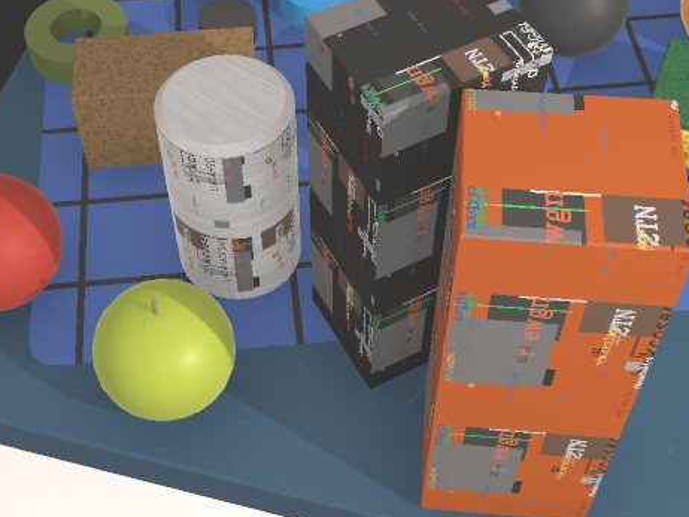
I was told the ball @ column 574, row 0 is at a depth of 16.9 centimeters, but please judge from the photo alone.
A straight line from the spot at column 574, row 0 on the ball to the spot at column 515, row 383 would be 30.7 centimeters long.
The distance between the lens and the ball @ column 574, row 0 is 67 centimeters.
